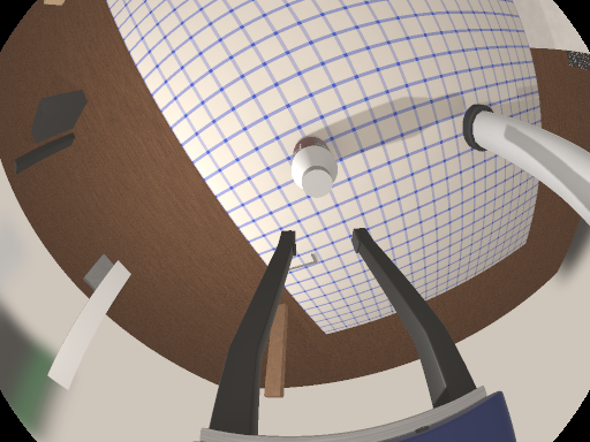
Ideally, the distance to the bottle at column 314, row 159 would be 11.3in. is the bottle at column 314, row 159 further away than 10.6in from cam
no
